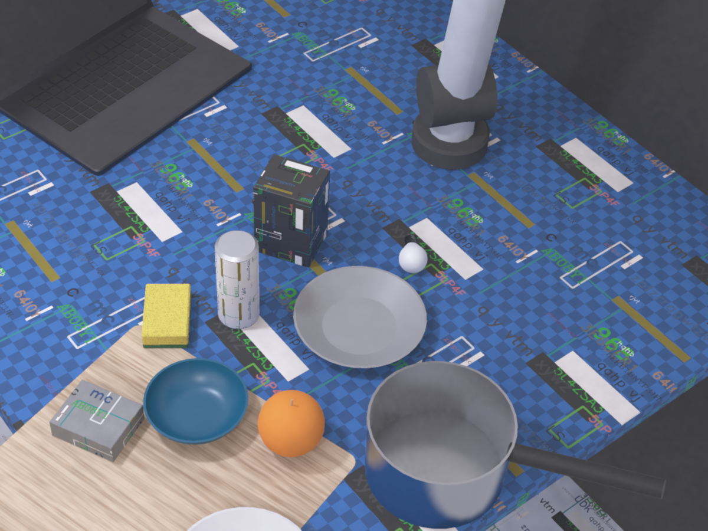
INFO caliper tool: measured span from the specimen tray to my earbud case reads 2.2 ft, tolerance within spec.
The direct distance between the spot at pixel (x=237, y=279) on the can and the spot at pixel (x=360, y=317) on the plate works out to 0.6 ft.
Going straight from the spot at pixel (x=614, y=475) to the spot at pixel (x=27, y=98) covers 3.4 ft.
